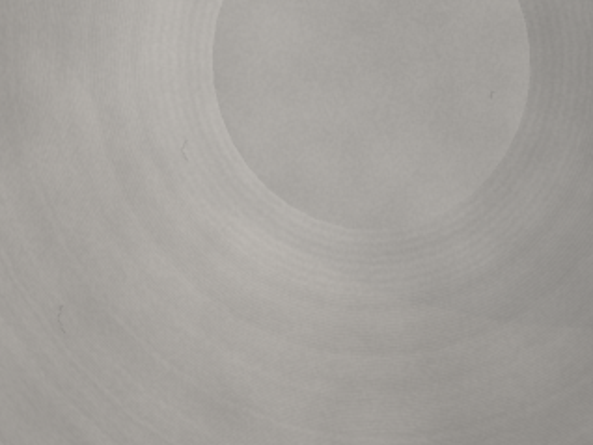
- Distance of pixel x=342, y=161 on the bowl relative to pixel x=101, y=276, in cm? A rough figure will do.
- Approximately 6 cm.
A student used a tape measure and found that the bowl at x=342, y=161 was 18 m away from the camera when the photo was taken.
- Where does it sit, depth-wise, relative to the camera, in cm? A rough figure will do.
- It looks closer to 18 cm, so I'd double-check that 18 m.
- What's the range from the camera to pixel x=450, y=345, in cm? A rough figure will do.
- Approximately 18 cm.
